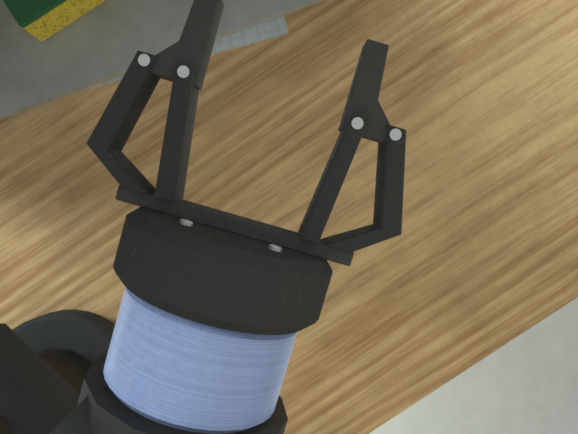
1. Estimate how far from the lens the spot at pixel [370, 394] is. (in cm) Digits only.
50.3
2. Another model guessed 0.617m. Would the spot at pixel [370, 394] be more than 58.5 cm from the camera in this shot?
No.
